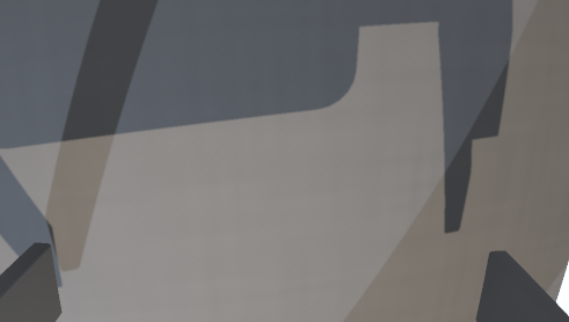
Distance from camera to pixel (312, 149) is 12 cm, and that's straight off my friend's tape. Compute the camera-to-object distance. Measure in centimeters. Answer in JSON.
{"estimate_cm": 12}
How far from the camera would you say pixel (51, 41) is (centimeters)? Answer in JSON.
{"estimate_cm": 9.8}
